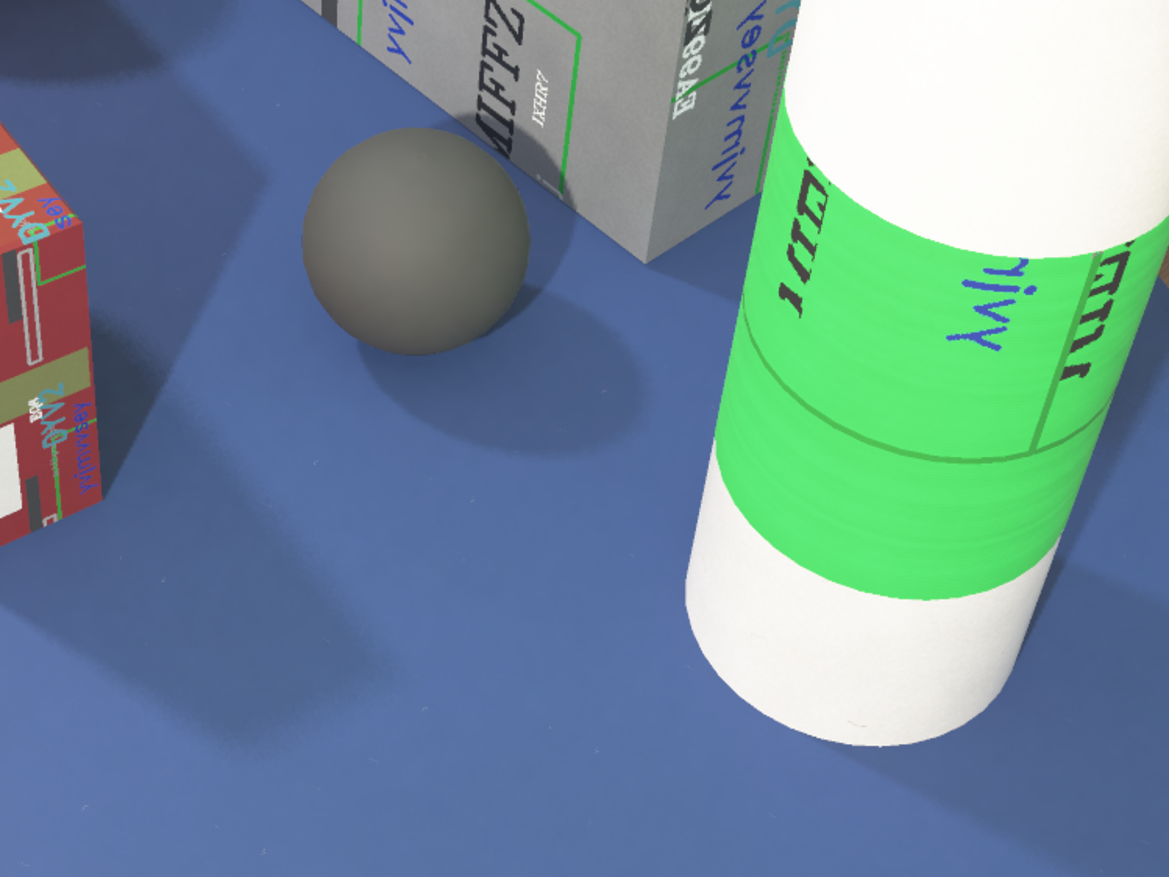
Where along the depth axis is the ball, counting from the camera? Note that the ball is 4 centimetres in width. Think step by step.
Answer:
True size = 4.0 cm (from the question)
Opposite edges: (303, 241), (529, 241)
Size in the image = 529 − 303 = 226 px
Focal length ≈ 2390 px
Distance from the camera = focal length × true size ÷ size in the image = 2390 × 4.0 ÷ 226 = 42.3 cm
